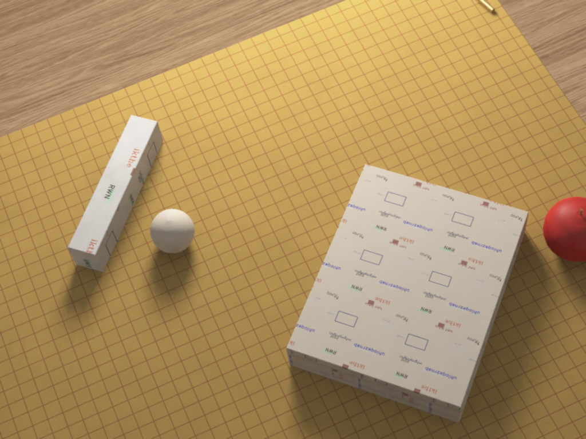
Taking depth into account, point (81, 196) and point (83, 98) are 1 m apart.
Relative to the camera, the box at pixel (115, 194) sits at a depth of 1.5 m.
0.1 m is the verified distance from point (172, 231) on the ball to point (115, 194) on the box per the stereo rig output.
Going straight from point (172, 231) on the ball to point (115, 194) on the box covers 0.1 m.
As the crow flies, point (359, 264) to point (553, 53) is 1.2 m.
